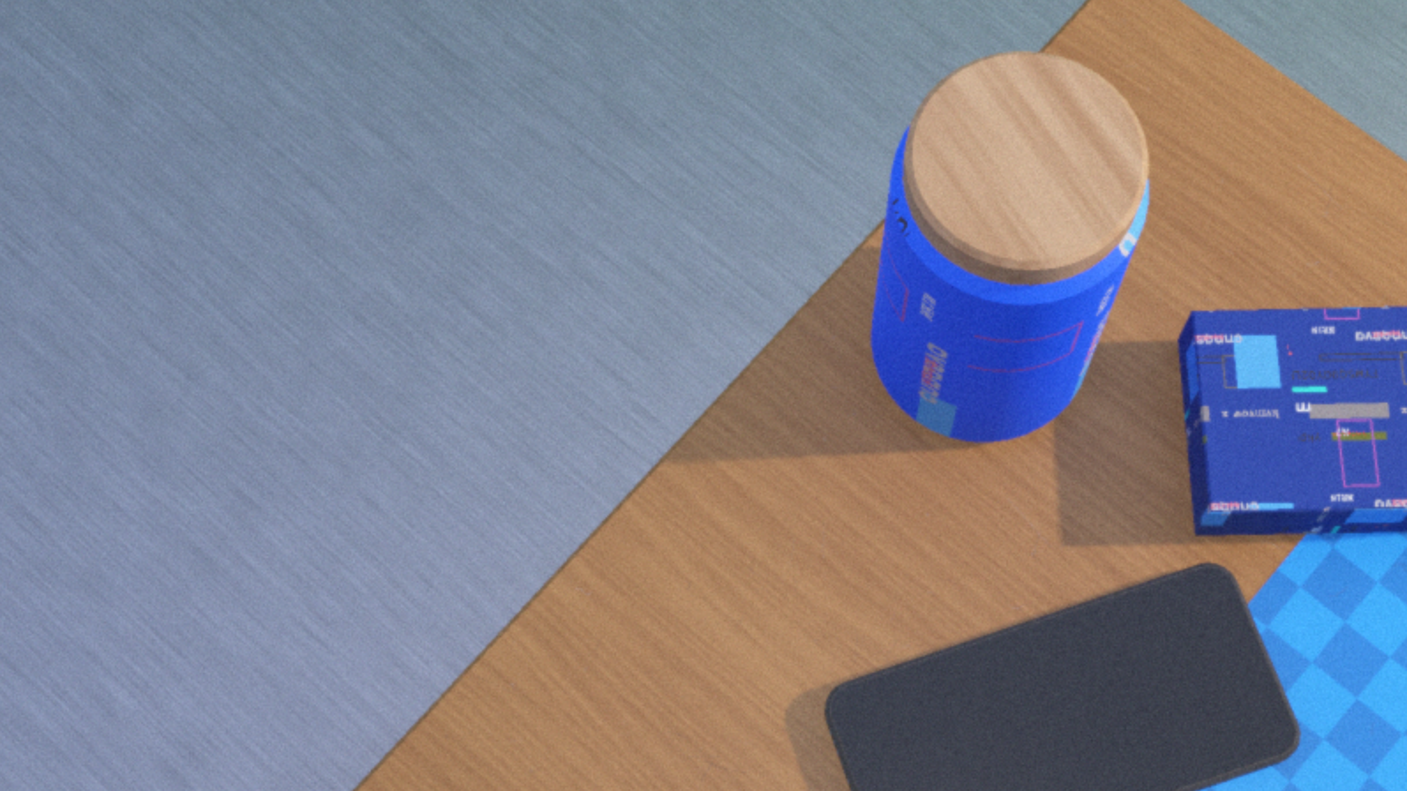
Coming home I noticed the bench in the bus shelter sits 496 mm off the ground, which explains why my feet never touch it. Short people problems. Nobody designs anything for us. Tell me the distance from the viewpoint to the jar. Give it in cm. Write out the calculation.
Actual size ≈ 7.2 cm
Opposite edges: (888, 201), (1116, 290)
Size in the image = √((1116 − 888)² + (290 − 201)²) = 245 px
Focal length ≈ 2200 px
Distance from the camera = focal length × actual size / size in the image = 2200 × 7.2 / 245 = 64.7 cm
